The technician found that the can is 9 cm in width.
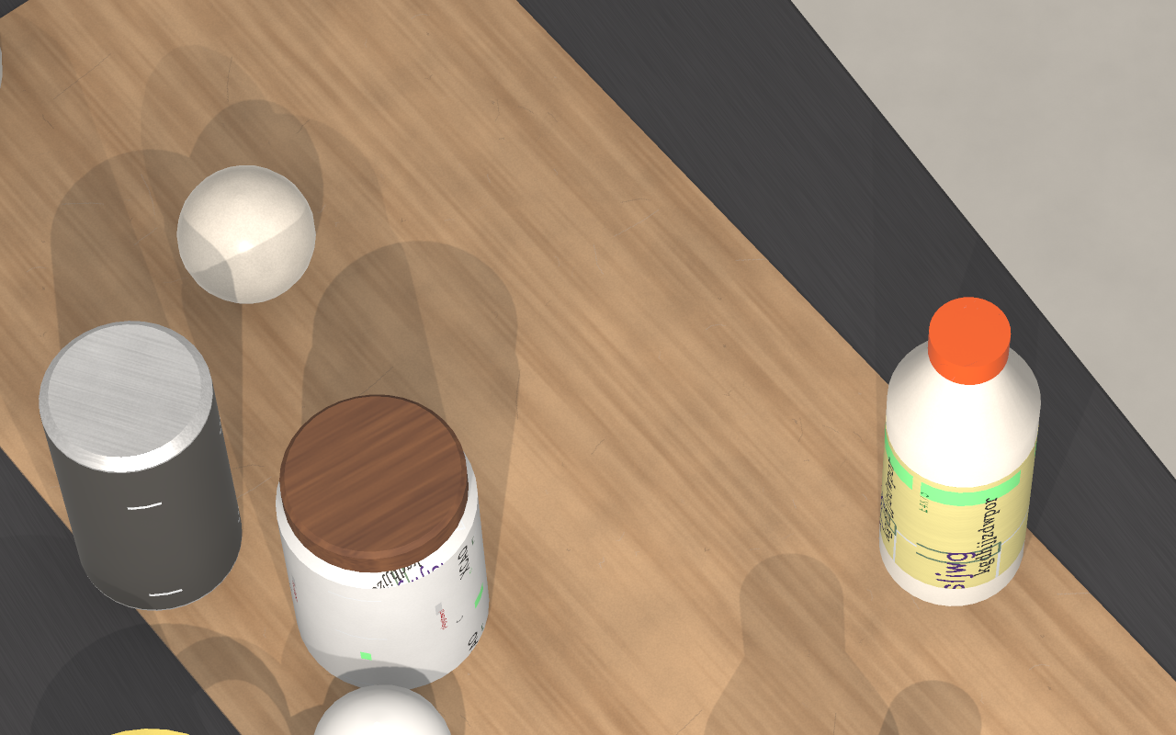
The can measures 9 cm across.
